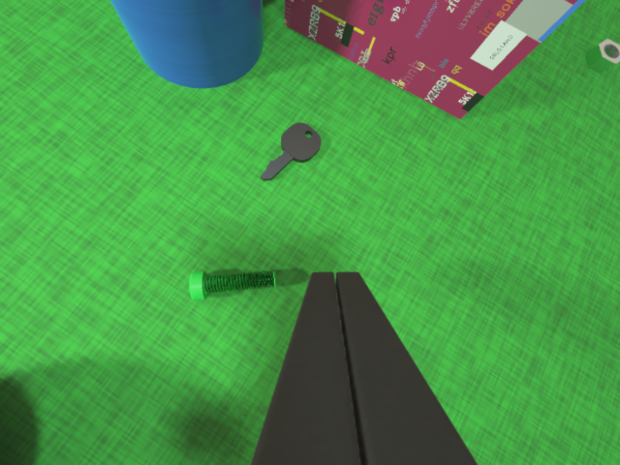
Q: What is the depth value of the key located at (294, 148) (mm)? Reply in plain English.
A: About 153 mm from the camera.
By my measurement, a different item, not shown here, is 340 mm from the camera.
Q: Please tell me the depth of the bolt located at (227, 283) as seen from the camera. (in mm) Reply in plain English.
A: Somewhere near 129 mm.
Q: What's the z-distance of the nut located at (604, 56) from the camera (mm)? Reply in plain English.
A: Close to 185 mm.
